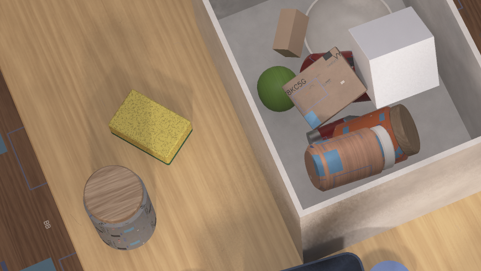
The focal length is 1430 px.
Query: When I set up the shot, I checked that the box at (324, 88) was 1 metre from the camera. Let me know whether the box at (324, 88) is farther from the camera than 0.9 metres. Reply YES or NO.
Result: YES.
